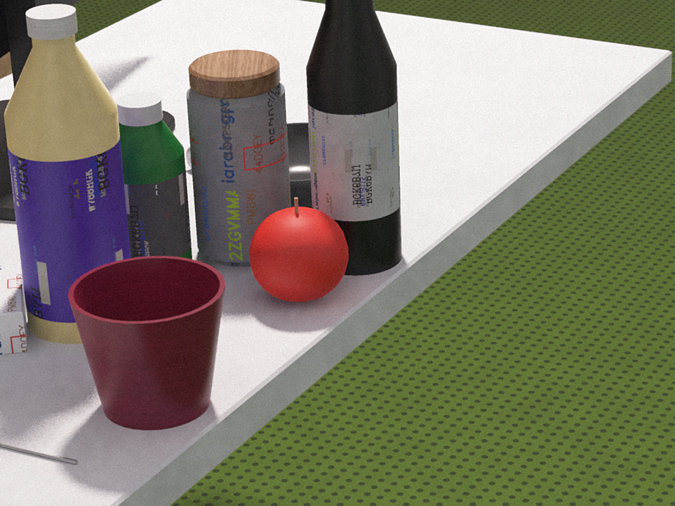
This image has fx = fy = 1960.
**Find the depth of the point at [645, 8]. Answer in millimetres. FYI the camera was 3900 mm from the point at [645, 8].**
3900 mm

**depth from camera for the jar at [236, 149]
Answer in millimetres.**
about 1305 mm

